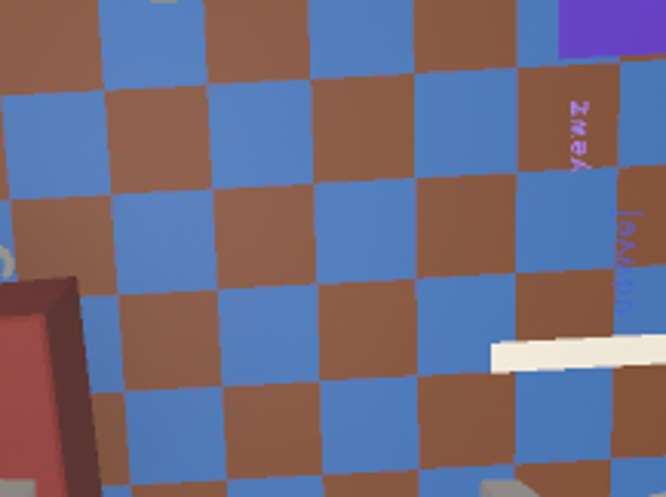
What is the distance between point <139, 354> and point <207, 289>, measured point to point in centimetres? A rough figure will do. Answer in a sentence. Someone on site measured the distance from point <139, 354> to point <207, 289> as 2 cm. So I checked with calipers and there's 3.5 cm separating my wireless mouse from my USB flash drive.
The Euclidean distance from point <139, 354> to point <207, 289> measures 2 cm.
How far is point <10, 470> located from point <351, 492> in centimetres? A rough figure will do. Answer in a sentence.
The vector from point <10, 470> to point <351, 492> has a length of 9 cm.
